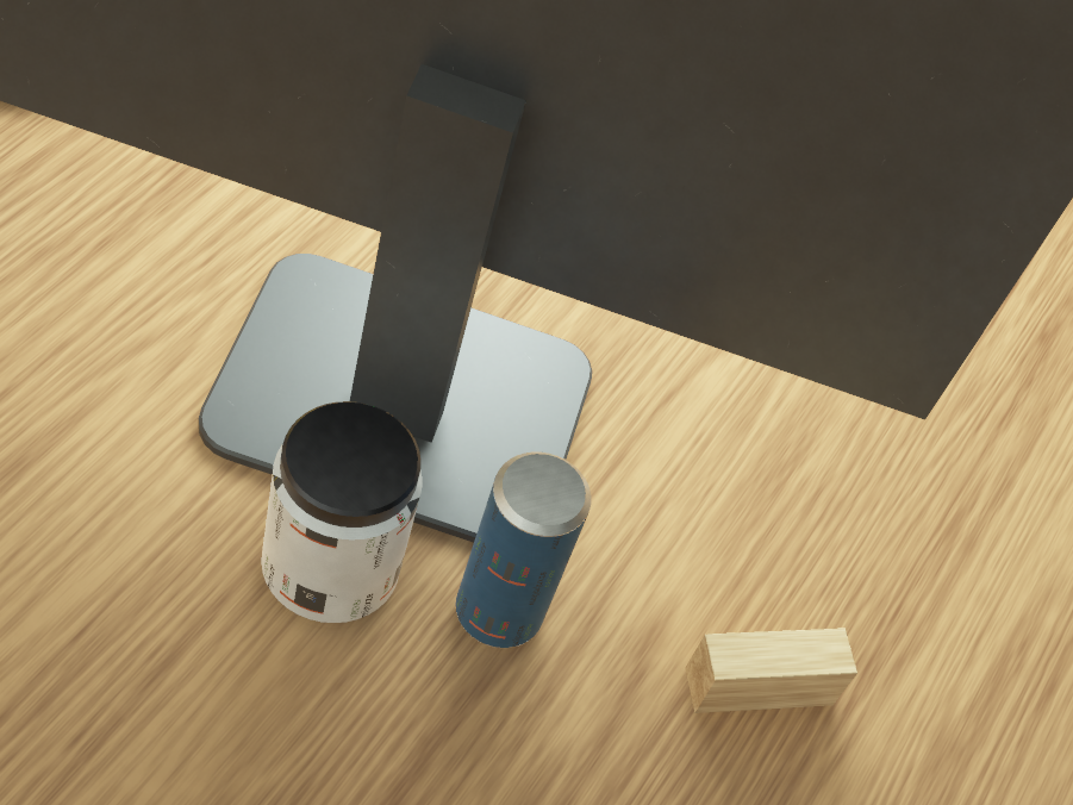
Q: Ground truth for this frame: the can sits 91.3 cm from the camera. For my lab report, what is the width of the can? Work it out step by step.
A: Distance from the camera = 91.3 cm (your figure)
Edges: (477, 535), (566, 565)
Apparent size = √((566 − 477)² + (565 − 535)²) = 94 px
Focal length ≈ 1680 px
Actual size = distance from the camera × apparent size / focal length = 91.3 × 94 / 1680 = 5.1 cm
